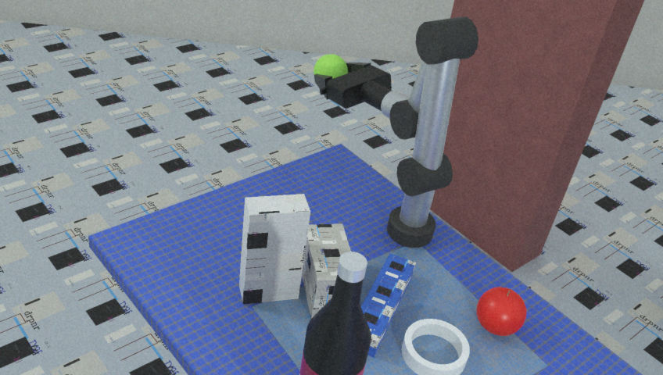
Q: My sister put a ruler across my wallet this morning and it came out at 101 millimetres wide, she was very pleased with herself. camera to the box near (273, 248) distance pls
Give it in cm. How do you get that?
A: True size ≈ 9.3 cm
Edge pixels: (241, 246), (304, 250)
Apparent size = √((304 - 241)² + (250 - 246)²) = 63 px
Focal length ≈ 710 px
Distance = focal length × true size / apparent size = 710 × 9.3 / 63 = 104.8 cm
